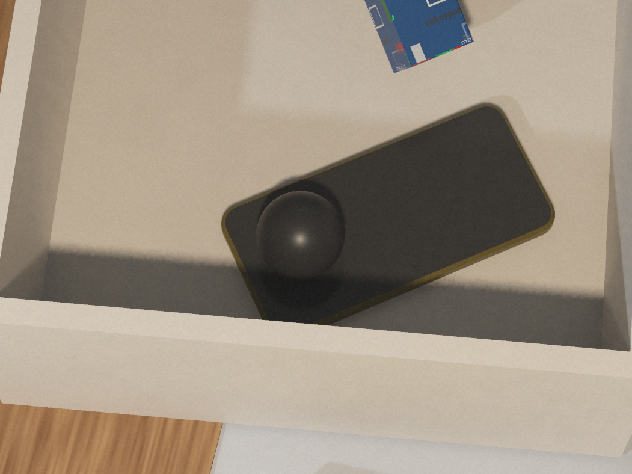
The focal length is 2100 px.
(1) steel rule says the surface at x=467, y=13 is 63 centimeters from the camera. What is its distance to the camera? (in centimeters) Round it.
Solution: The depth is 63 centimeters.
